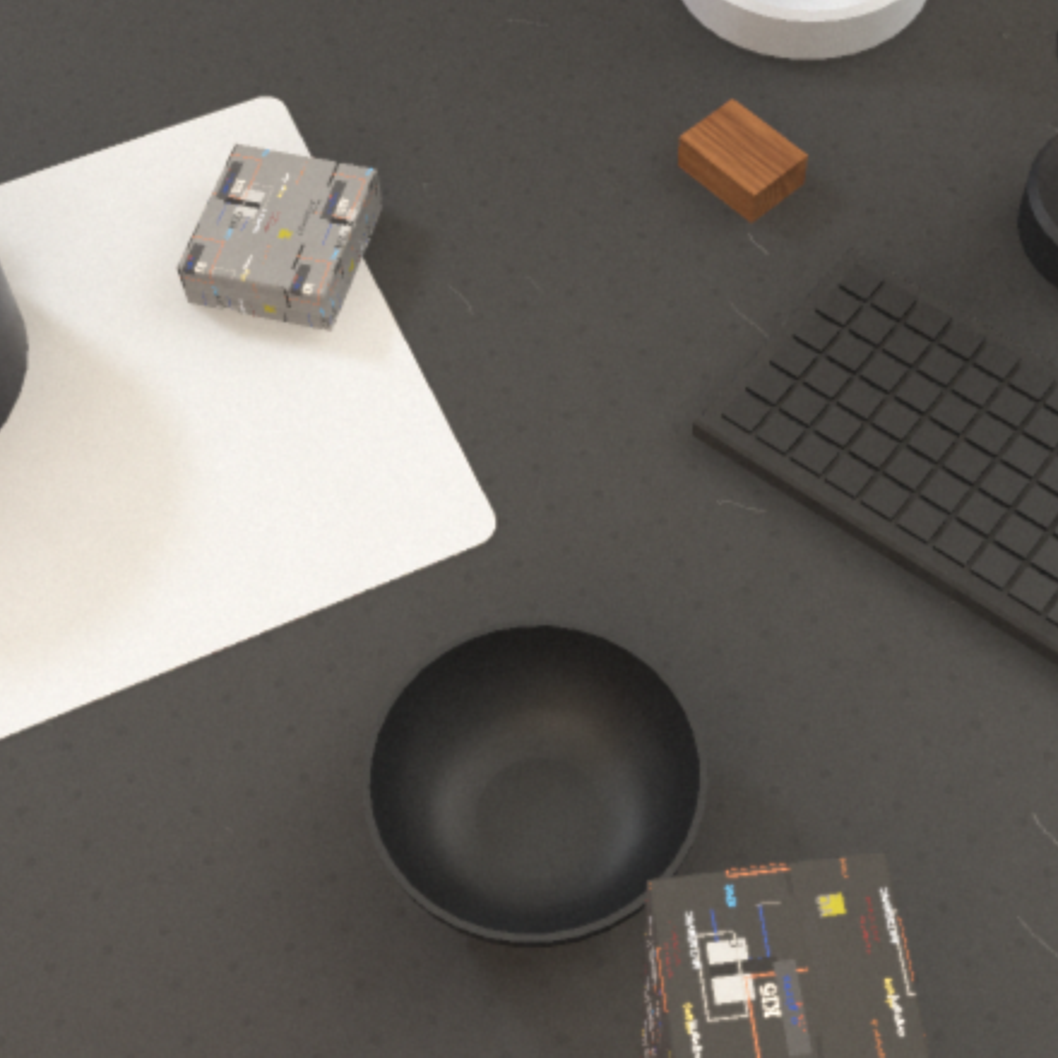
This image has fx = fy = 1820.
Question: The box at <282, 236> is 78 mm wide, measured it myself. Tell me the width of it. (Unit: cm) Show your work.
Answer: Physical size = 7.8 cm (your figure)
Answer: 7.8 cm
